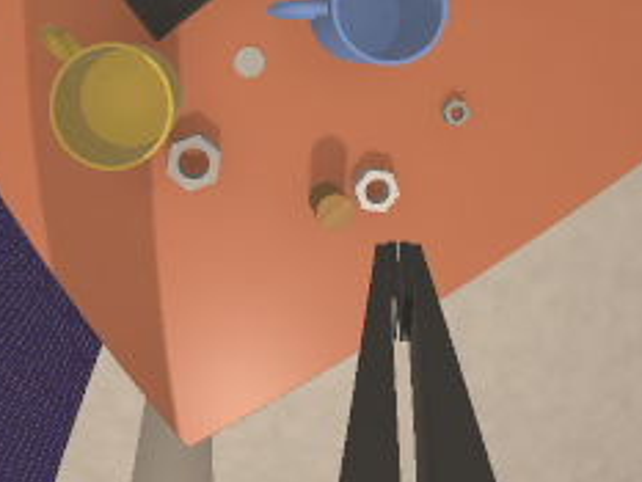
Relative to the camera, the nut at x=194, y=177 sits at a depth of 497mm.
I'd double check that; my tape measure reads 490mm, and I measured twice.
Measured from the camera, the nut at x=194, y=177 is 490mm away.
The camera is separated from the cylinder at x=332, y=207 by 478mm.
